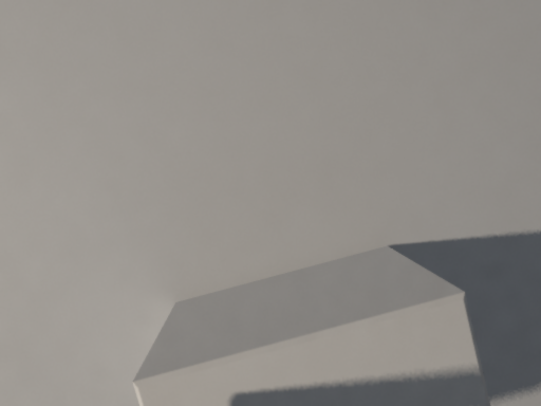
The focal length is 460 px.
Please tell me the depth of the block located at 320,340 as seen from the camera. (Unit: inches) 4.8 inches
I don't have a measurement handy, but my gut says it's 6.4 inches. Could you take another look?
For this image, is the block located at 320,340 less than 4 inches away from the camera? No
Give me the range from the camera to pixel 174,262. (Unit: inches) 7.6 inches
